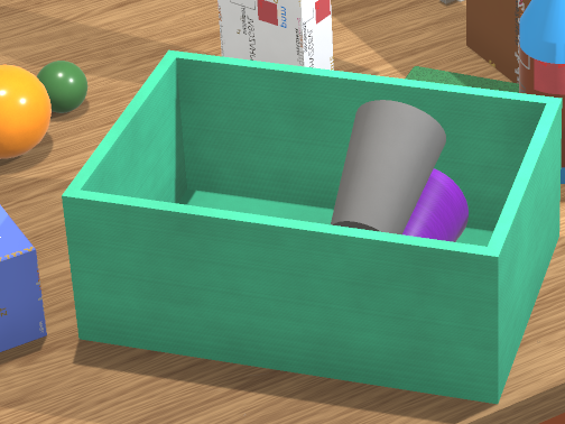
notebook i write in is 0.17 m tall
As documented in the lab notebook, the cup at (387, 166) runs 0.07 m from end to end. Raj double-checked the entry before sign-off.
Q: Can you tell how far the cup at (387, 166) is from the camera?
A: It's 1.1 m away.
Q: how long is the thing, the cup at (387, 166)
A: Using the given value, 0.07 m.
